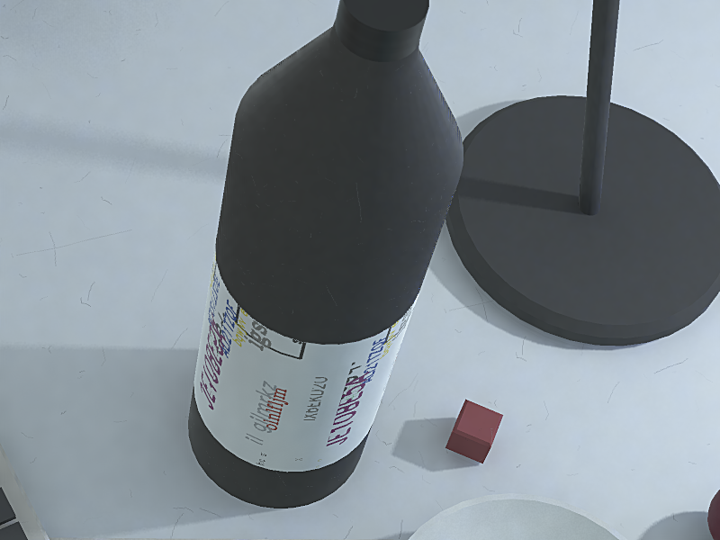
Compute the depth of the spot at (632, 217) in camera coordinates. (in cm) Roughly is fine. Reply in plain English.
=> Along the camera's viewing axis, the spot at (632, 217) is 89 cm out.
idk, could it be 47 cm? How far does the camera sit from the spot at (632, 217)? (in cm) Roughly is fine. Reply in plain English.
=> The scene depth at the spot at (632, 217) is 89 cm.
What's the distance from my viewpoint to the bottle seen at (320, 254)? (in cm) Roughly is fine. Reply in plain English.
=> The camera is separated from the bottle seen at (320, 254) by 60 cm.
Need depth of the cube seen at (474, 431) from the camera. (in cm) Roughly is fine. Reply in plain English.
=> The distance from the camera to the cube seen at (474, 431) is 80 cm.
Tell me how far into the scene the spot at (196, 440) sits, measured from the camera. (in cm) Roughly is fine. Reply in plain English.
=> Along the camera's viewing axis, the spot at (196, 440) is 78 cm out.
